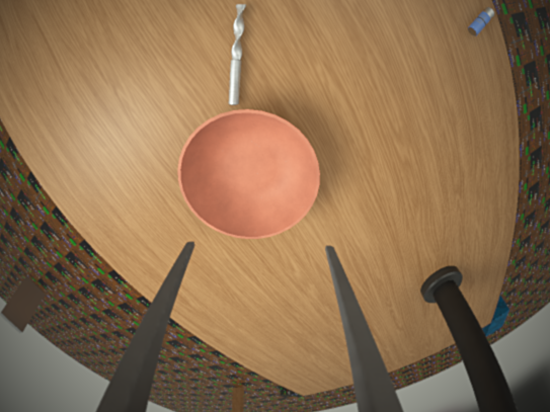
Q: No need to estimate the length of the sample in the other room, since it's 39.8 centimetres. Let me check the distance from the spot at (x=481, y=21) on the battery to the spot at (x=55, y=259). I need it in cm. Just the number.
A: 232.1
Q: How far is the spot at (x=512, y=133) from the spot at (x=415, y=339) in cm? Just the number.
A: 54.5
